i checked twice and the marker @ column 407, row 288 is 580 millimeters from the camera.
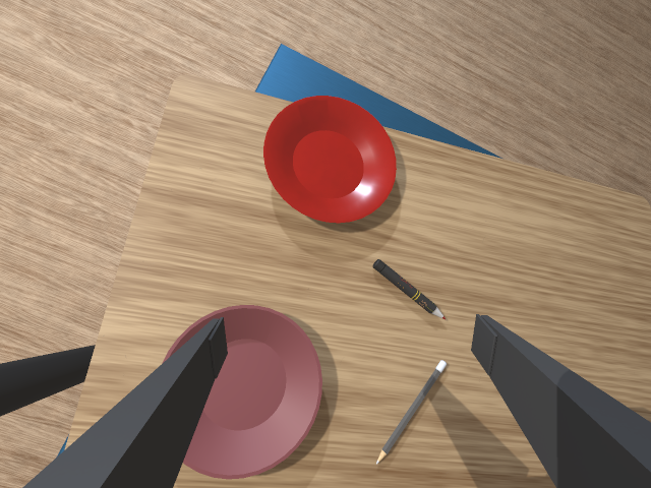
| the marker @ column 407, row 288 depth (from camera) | 580 millimeters |
